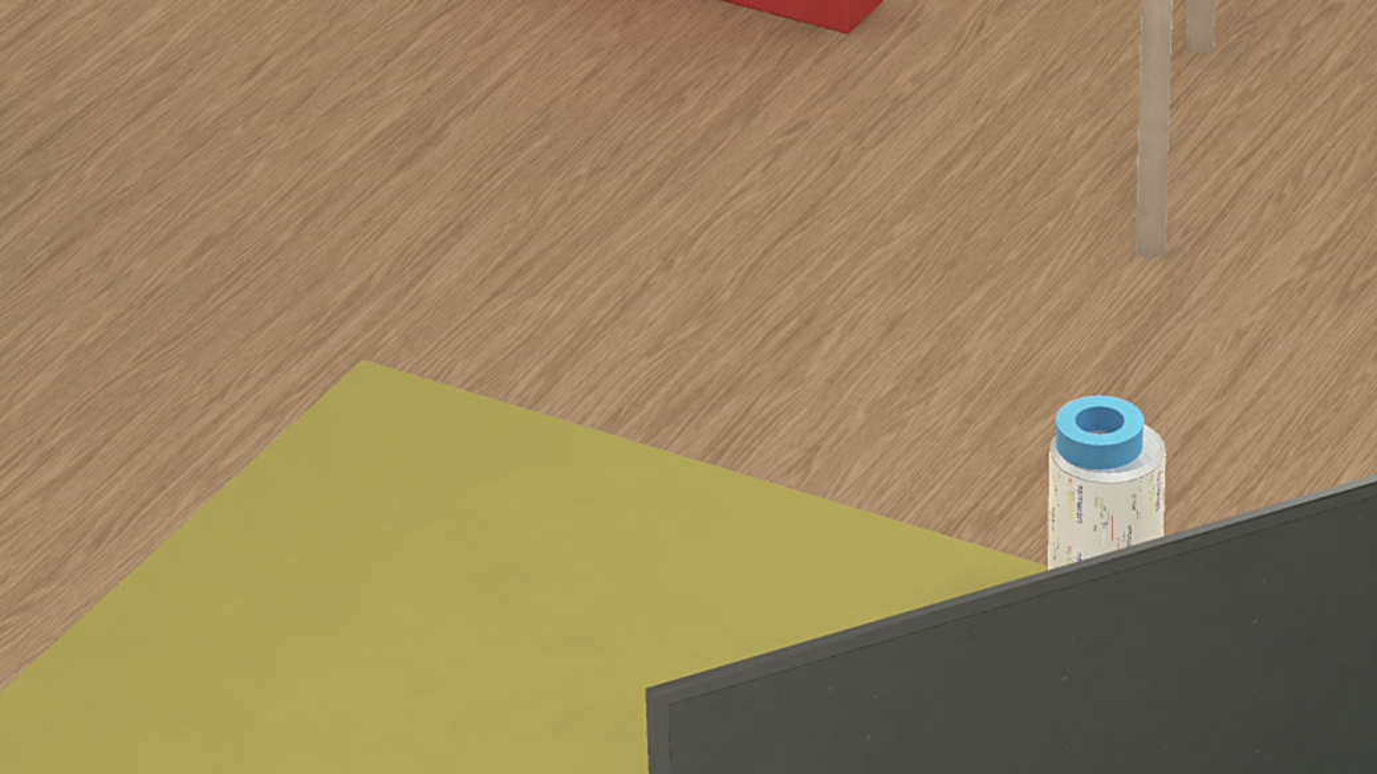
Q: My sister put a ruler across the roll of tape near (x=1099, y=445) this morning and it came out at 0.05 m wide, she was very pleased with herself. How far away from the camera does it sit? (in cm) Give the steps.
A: True size = 5.0 cm (as stated)
Opposite edges: (1056, 432), (1142, 432)
Apparent size = 1142 − 1056 = 86 px
Focal length ≈ 5610 px
Depth = focal length × true size / apparent size = 5610 × 5.0 / 86 = 326.2 cm
